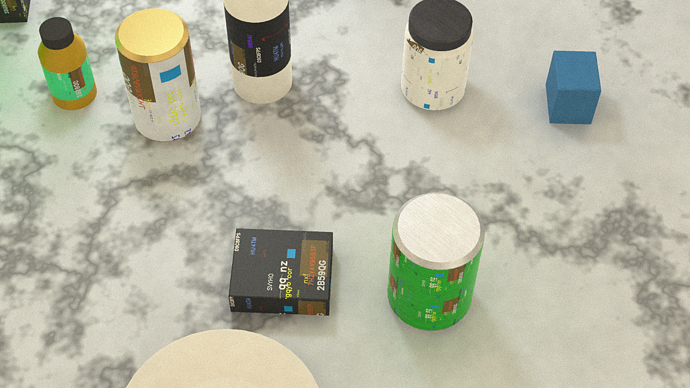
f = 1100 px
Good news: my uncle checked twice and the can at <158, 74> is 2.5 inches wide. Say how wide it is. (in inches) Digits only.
2.5

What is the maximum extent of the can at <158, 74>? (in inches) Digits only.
5.1

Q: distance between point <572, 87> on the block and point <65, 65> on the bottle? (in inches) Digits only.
18.6

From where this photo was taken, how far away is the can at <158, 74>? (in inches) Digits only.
38.2

